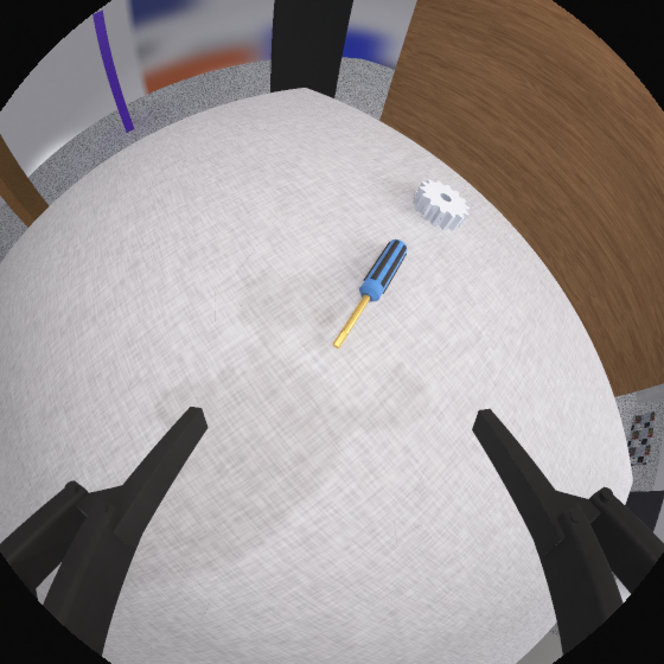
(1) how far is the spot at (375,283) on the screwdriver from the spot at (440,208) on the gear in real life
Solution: About 110 millimetres.
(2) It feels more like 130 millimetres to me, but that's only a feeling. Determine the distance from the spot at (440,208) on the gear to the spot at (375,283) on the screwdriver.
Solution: About 110 millimetres.
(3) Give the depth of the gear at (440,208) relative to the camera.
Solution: About 186 millimetres.
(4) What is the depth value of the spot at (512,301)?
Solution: About 190 millimetres.
